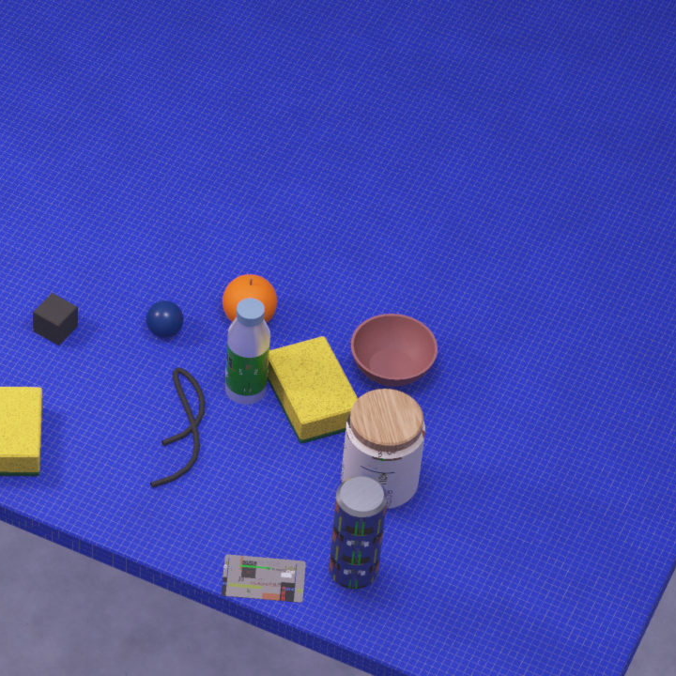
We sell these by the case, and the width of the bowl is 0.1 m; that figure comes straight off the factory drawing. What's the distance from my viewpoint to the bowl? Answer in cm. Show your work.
Actual size = 10.0 cm (your figure)
Edges: (351, 350), (437, 350)
Apparent size = 437 - 351 = 86 px
Focal length ~ 2880 px
Distance = focal length * actual size / apparent size = 2880 * 10.0 / 86 = 334.9 cm
